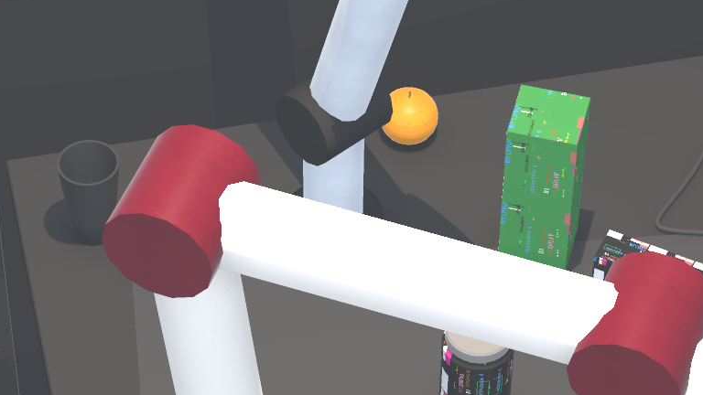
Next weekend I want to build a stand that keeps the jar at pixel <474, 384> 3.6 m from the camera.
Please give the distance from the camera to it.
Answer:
2.93 m
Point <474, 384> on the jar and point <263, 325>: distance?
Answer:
0.28 m
